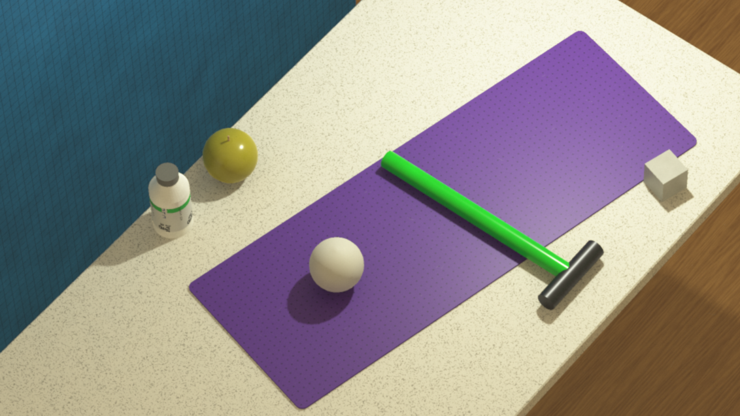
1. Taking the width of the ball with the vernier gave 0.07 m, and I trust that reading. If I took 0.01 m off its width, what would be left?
0.06 m
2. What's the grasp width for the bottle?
around 0.05 m
